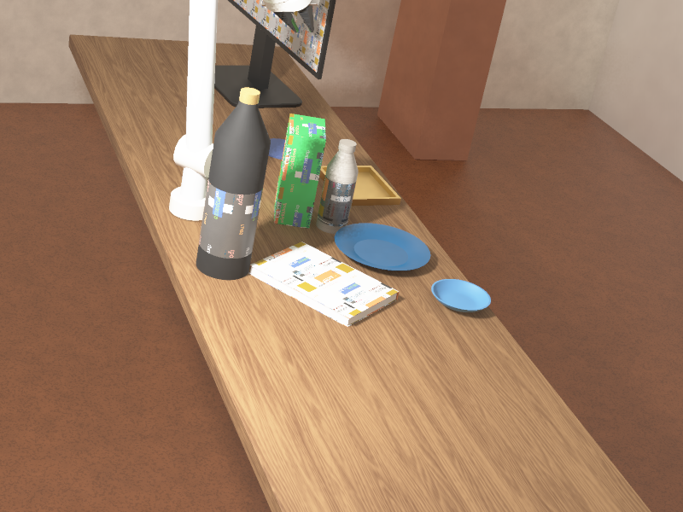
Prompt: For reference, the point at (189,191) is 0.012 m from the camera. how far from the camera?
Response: Roughly 2.29 m. The 0.012 m figure must have the wrong number or unit.

